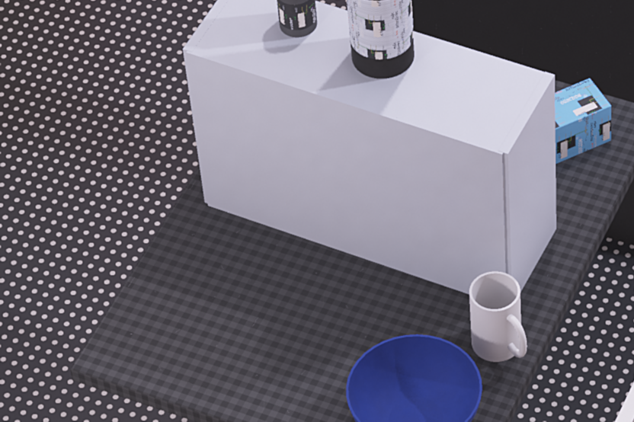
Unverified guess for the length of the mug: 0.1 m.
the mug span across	0.07 m
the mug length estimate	0.13 m
